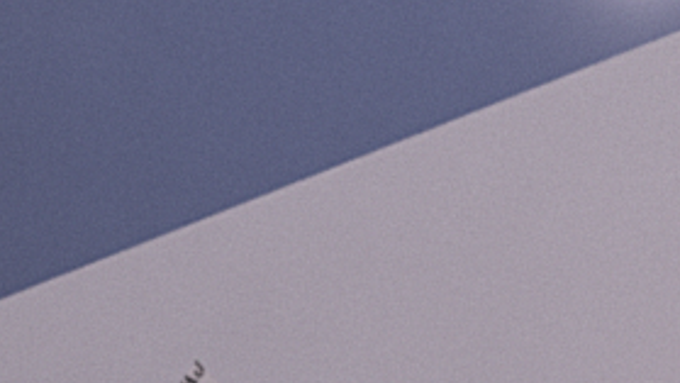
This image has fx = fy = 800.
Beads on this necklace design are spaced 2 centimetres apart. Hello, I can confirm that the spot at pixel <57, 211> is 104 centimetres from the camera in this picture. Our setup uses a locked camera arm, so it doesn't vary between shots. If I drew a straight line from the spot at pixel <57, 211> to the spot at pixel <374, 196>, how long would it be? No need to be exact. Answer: 89 centimetres.
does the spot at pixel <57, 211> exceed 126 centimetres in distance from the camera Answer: No.
